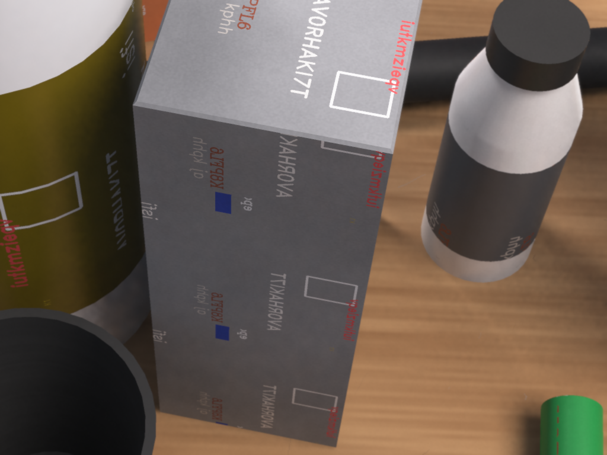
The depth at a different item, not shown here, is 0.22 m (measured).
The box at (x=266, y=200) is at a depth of 0.32 m.
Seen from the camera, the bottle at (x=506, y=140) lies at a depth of 0.406 m.
